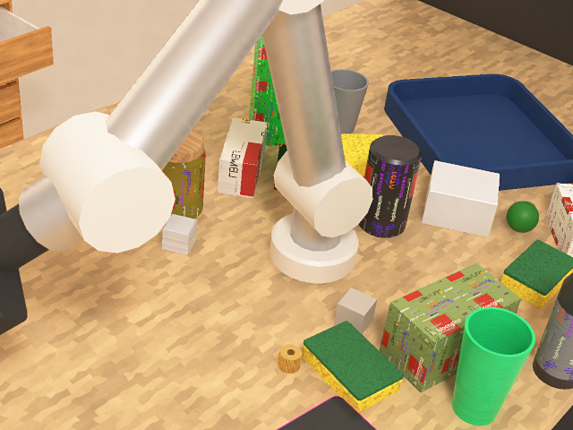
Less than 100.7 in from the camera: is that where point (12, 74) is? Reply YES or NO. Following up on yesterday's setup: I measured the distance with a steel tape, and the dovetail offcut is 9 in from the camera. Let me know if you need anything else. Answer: YES
